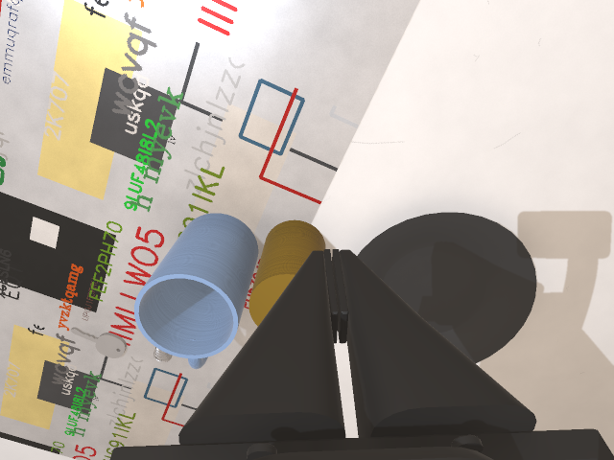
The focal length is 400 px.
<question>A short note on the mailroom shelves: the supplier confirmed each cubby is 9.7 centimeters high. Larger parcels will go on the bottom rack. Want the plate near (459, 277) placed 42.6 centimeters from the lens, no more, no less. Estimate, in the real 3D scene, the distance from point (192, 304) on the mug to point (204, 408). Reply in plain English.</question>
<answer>Taking depth into account, point (192, 304) on the mug and point (204, 408) are 25.7 centimeters apart.</answer>
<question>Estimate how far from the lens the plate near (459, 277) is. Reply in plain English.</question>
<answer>The plate near (459, 277) sits 34.6 centimeters from the camera.</answer>
